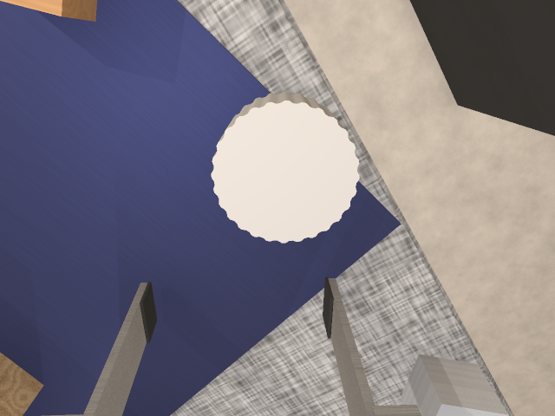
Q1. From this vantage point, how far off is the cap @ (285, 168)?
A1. 14.1 cm.

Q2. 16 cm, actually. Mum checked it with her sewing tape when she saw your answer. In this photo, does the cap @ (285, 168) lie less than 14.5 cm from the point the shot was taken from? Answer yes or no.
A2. No.

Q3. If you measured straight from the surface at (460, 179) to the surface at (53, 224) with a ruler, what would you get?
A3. 118.3 cm.

